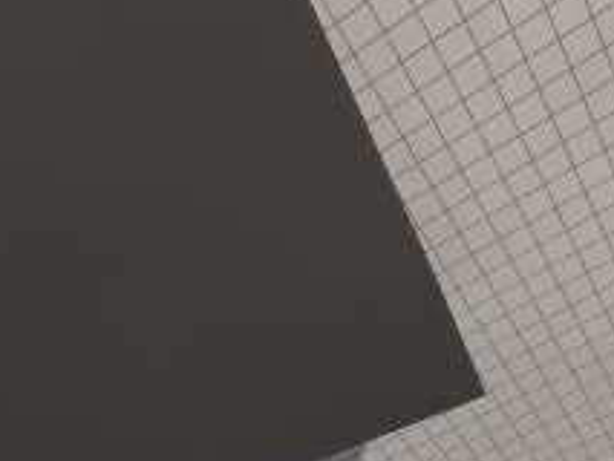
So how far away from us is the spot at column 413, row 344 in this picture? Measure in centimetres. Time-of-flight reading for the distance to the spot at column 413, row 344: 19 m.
Roughly 19.1 cm. The 19 m figure must have the wrong number or unit.
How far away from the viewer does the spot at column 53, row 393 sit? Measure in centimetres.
19 cm.
